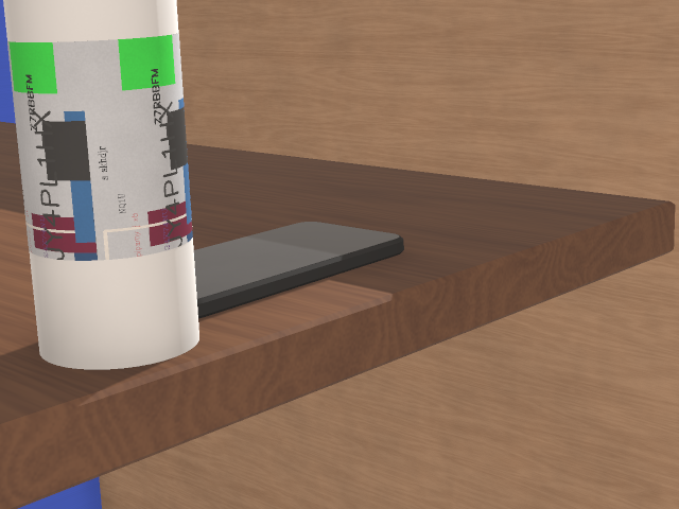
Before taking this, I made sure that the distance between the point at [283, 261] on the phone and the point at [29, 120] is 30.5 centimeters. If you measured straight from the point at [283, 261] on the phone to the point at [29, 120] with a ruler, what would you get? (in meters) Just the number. 0.305
